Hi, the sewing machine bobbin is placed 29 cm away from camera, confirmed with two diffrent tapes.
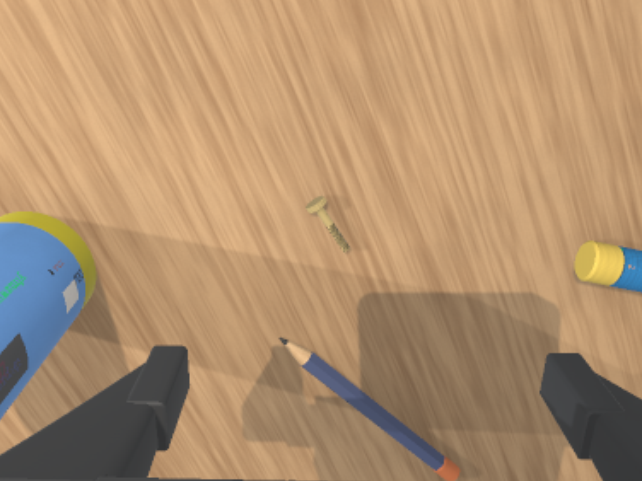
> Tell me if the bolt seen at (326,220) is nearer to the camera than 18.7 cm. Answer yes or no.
No.
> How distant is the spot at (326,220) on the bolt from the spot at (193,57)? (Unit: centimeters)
Roughly 8.9 cm.
